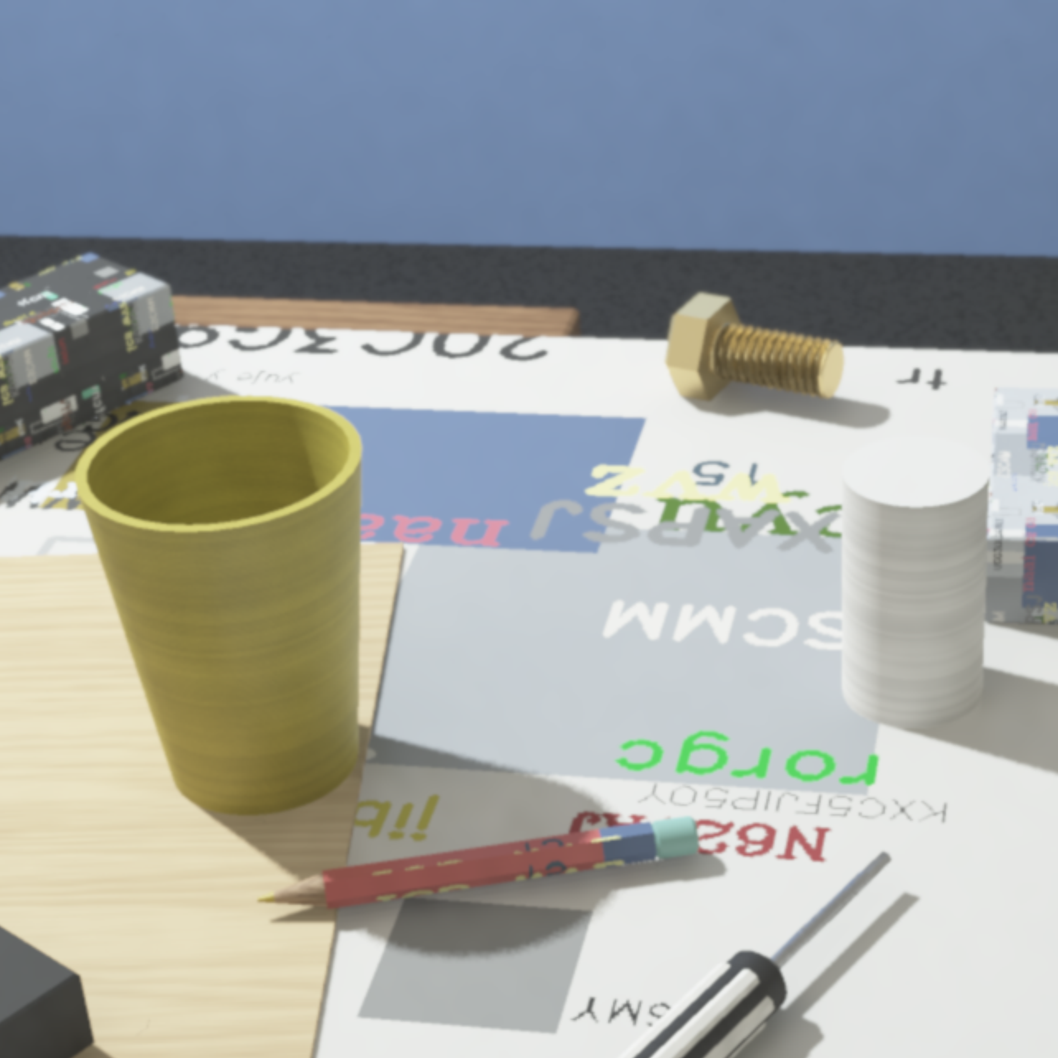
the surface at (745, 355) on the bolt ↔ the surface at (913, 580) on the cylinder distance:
203 mm
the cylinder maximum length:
80 mm
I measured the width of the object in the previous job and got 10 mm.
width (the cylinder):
38 mm
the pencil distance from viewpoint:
635 mm
